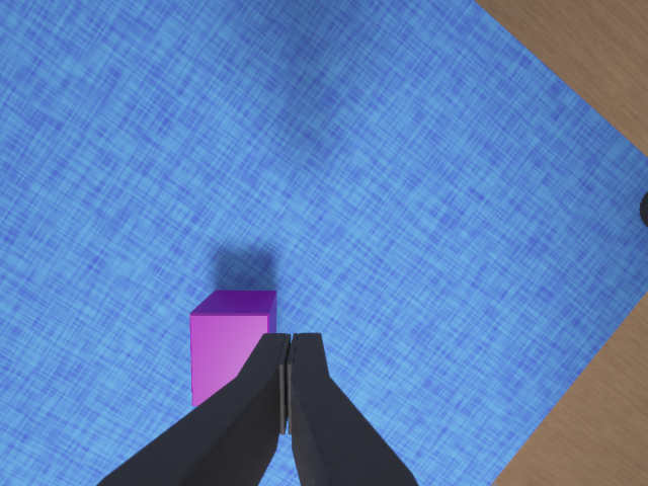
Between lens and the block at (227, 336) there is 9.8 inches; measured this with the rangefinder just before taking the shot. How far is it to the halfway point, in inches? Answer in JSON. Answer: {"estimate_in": 4.9}
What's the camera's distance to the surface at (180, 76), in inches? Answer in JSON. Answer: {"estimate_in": 11.5}
